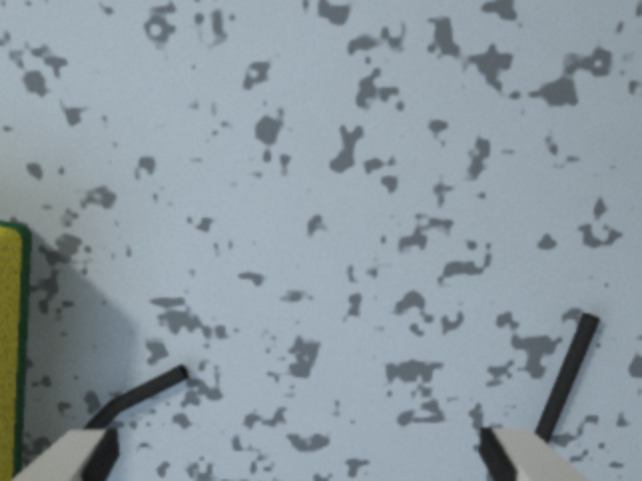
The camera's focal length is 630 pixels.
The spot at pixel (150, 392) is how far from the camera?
193 millimeters

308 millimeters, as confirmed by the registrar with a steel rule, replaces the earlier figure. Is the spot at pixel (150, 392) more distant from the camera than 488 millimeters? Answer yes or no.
no

